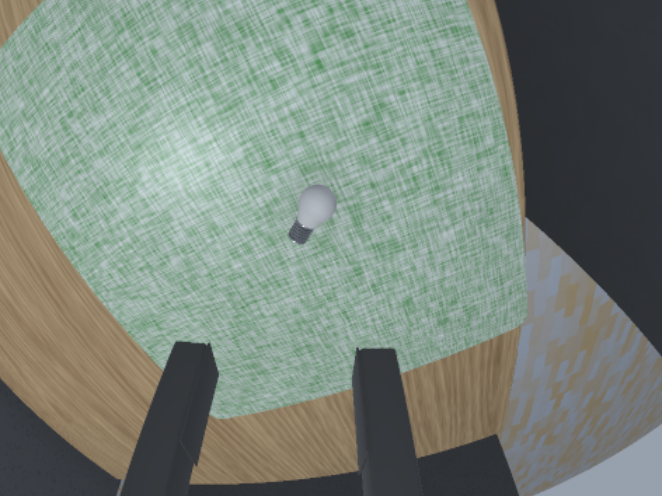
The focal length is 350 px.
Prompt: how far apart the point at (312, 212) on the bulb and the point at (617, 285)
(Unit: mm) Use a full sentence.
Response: The vector from the point at (312, 212) on the bulb to the point at (617, 285) has a length of 674 mm.

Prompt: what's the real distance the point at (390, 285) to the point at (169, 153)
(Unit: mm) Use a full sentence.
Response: The segment joining the point at (390, 285) and the point at (169, 153) has a length of 194 mm.

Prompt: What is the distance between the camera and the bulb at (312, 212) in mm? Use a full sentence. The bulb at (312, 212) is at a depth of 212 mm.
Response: The camera depth at the bulb at (312, 212) is 212 mm.

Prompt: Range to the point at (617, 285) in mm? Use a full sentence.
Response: The camera sees the point at (617, 285) at a depth of 524 mm.

